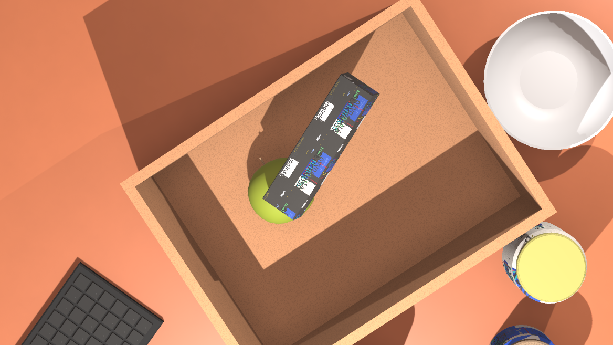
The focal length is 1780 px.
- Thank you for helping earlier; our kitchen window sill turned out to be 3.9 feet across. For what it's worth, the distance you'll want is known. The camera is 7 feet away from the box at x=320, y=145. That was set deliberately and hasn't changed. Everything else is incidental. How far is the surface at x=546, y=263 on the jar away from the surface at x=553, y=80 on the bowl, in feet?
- Straight line: 0.9 feet.
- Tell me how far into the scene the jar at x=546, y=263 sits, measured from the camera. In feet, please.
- 7 feet from the camera.
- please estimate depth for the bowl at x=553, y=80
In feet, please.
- 7.4 feet.
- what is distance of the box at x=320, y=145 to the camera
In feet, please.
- It's 7 feet away.
